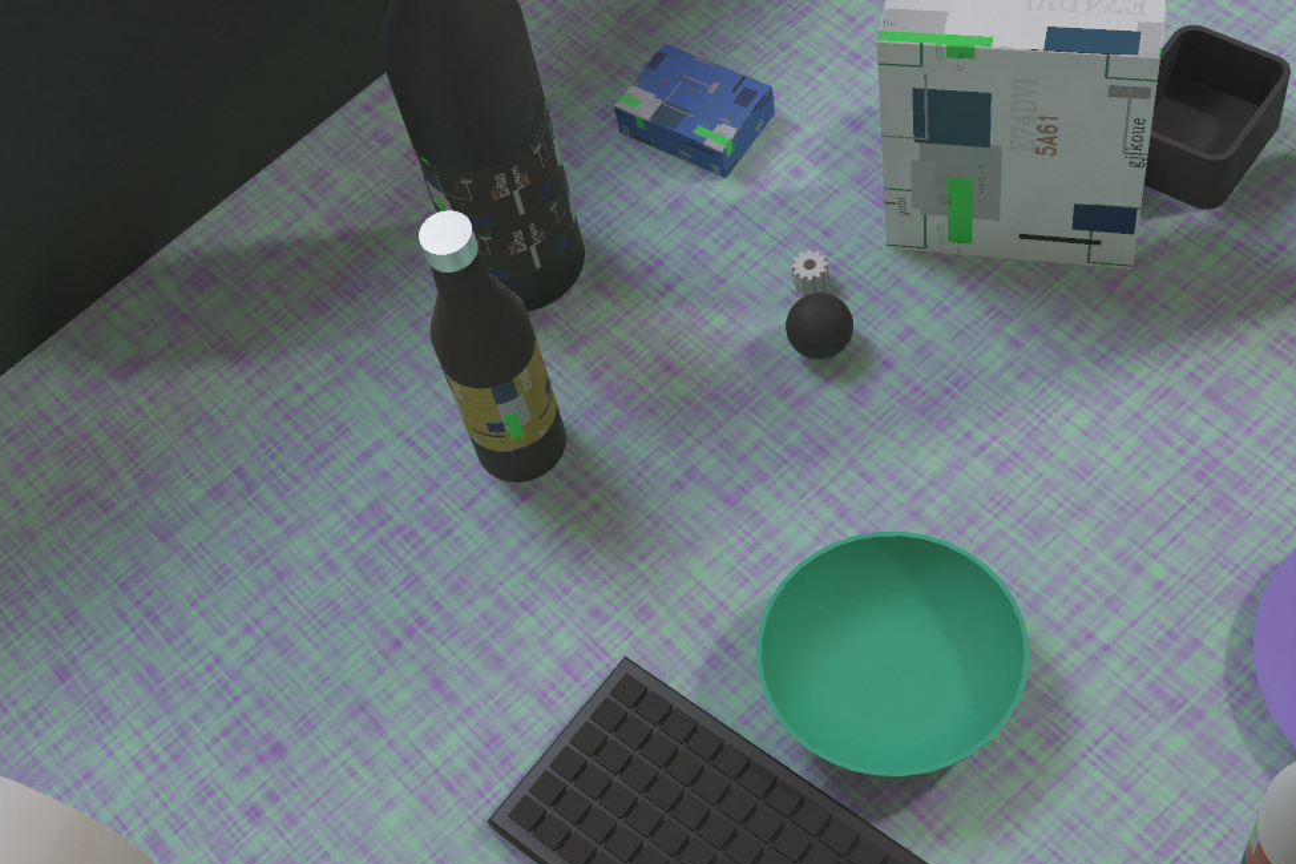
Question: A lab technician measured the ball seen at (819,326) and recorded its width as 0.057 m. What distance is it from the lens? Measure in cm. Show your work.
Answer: Real size = 5.7 cm, as given
Opposite edges: (796, 349), (843, 302)
Apparent size = √((843 - 796)² + (349 - 302)²) = 66 px
Focal length ≈ 2020 px
Distance from the camera = focal length · real size / apparent size = 2020 · 5.7 / 66 = 174.5 cm
